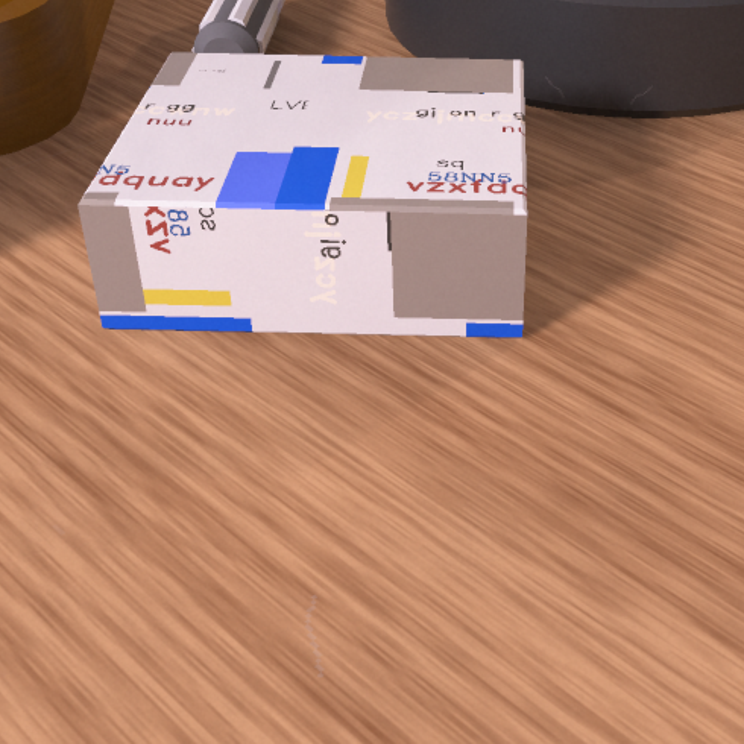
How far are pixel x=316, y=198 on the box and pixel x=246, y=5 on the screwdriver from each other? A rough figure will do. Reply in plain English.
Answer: 13cm or so.
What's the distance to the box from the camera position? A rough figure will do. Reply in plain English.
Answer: The box sits about 21cm away.
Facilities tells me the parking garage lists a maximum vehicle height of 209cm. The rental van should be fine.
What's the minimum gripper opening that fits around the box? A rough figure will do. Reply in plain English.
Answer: Approximately 8cm.
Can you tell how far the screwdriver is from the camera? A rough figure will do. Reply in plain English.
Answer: 32cm or so.
